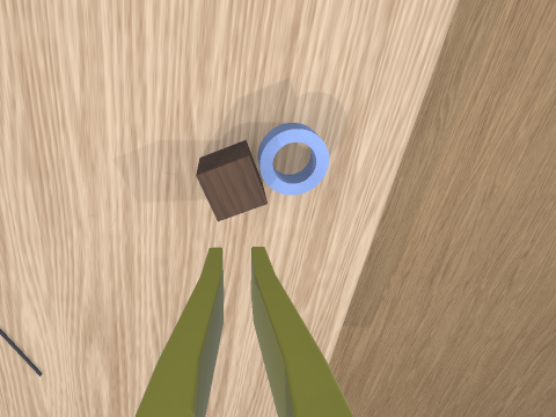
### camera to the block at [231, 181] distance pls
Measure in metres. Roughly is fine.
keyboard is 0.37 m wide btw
~0.24 m

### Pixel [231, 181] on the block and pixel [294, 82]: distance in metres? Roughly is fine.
~0.08 m

